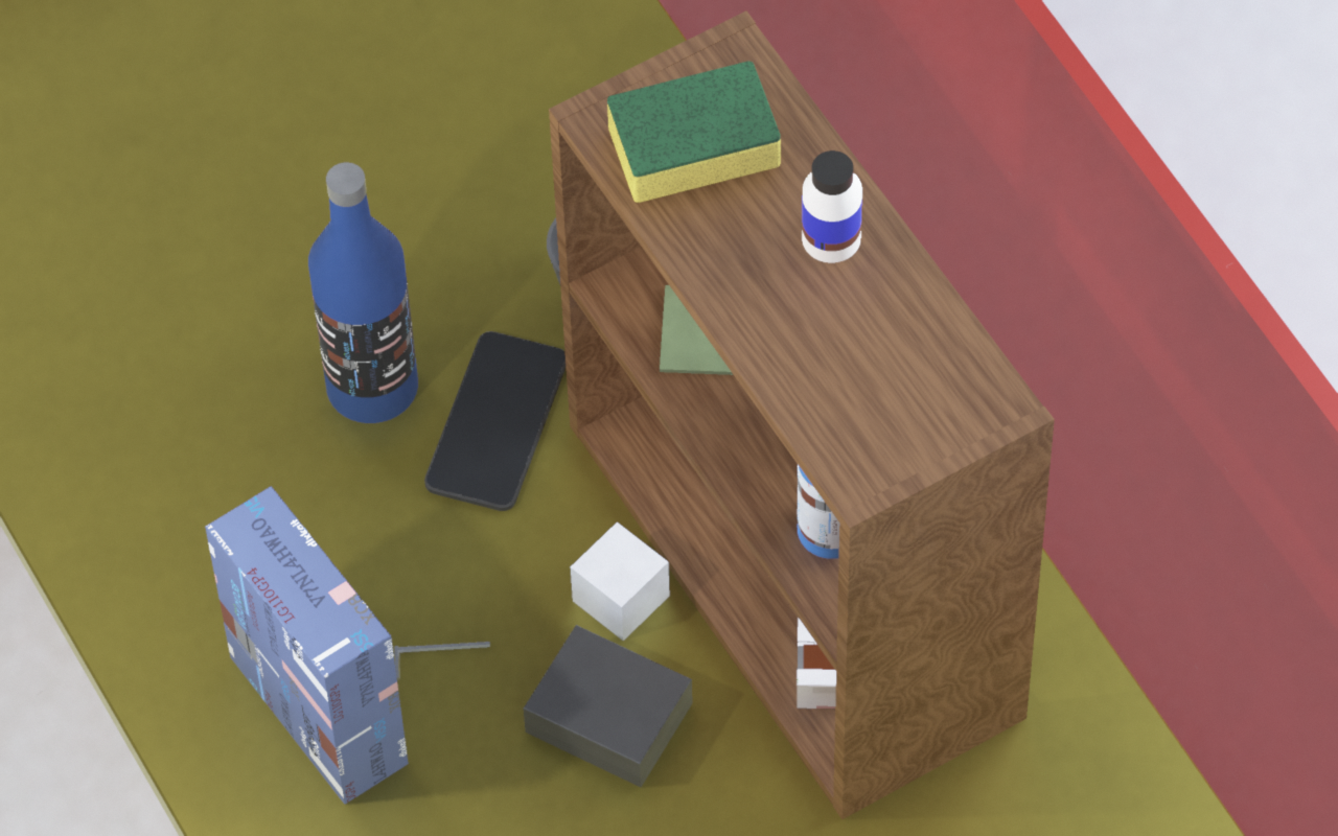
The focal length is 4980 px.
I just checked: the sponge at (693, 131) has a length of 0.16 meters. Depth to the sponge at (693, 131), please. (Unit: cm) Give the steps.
Physical size = 16.0 cm (as stated)
Opposite edges: (617, 150), (771, 111)
Apparent size = √((771 − 617)² + (150 − 111)²) = 159 px
Depth = focal length × physical size ÷ apparent size = 4980 × 16.0 ÷ 159 = 501.1 cm
